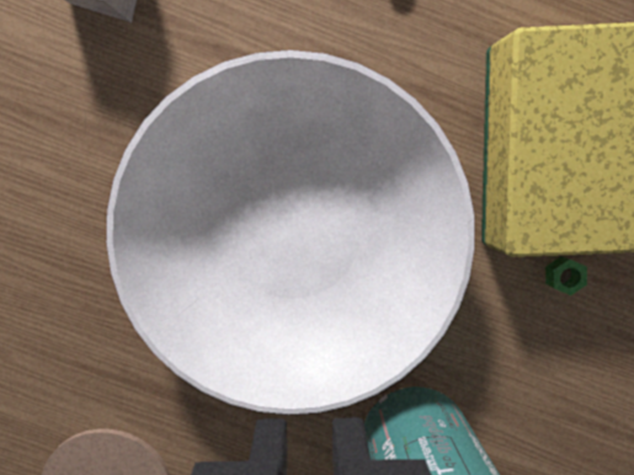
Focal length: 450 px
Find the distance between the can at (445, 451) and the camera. Roughly 0.221 m.
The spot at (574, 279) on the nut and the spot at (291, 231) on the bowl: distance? Roughly 0.172 m.
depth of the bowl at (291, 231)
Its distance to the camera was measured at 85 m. I think there's been a mix-up: it looks like 0.268 m, not 85 m.
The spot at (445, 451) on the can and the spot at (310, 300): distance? Roughly 0.107 m.
